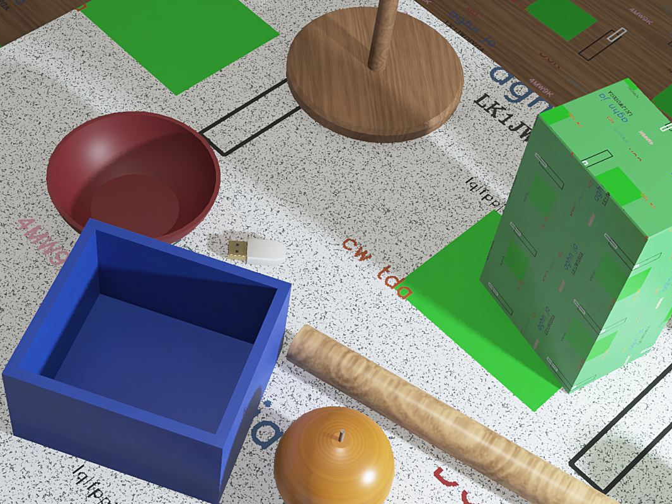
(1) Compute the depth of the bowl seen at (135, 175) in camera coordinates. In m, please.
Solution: 0.833 metres.
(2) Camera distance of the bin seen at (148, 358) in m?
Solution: 0.752 metres.
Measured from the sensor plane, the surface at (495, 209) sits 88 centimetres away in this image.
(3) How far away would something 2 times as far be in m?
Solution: 1.76 metres.
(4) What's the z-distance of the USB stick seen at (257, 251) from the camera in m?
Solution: 0.825 metres.
